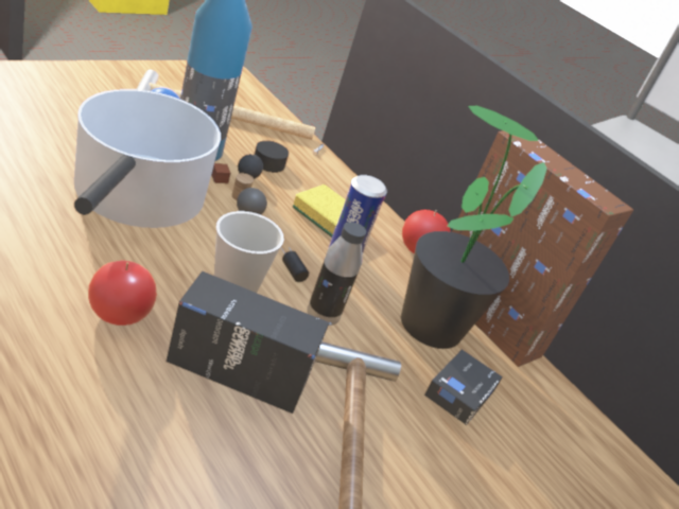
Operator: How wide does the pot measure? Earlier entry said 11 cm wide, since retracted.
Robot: approximately 18.7 cm
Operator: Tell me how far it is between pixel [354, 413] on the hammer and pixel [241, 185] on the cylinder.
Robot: approximately 45.8 cm
